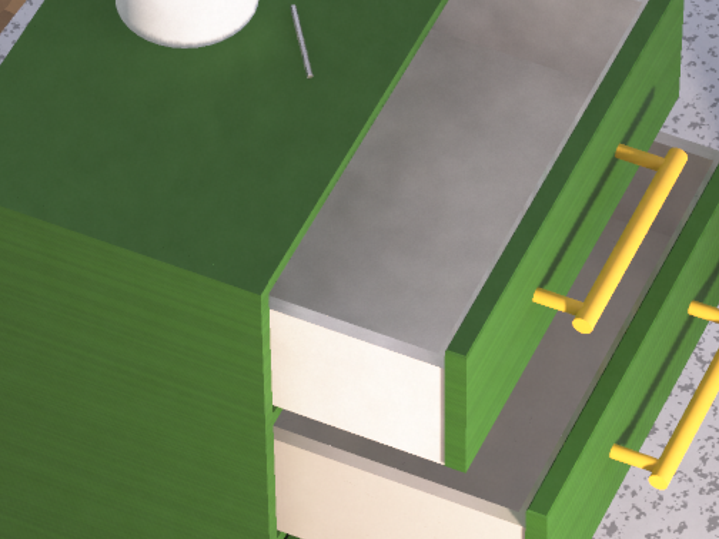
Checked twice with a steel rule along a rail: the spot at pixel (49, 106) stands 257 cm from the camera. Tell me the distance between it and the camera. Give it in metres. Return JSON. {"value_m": 2.57}
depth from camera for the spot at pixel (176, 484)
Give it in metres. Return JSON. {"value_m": 2.63}
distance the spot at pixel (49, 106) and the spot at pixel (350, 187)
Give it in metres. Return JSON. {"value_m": 0.18}
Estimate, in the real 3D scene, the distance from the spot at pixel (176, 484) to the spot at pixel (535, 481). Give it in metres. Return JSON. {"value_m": 0.18}
